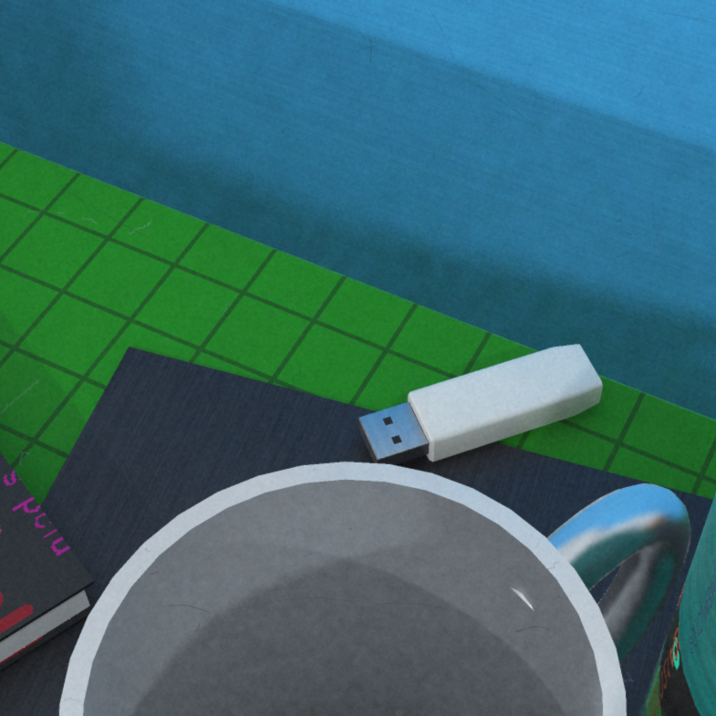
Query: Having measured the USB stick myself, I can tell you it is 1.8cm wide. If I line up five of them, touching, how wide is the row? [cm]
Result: 9cm.
